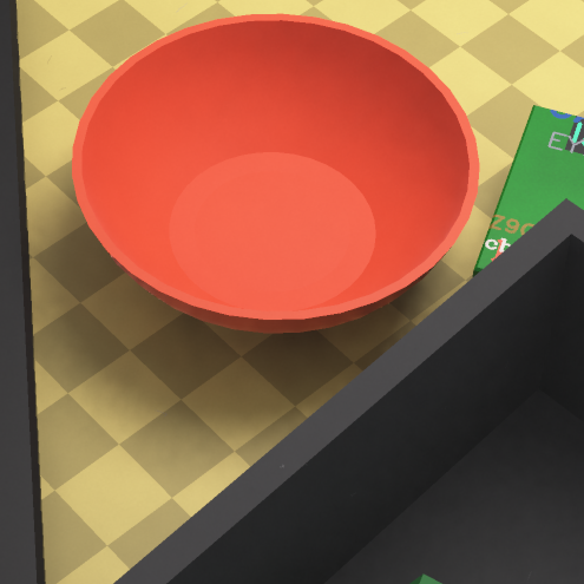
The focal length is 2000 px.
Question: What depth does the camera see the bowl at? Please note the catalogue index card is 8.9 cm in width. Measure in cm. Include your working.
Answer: True size ≈ 12.1 cm
Endpoints: (72, 174), (478, 174)
Apparent size = 478 - 72 = 406 px
Depth = focal length × true size / apparent size = 2000 × 12.1 / 406 = 59.6 cm
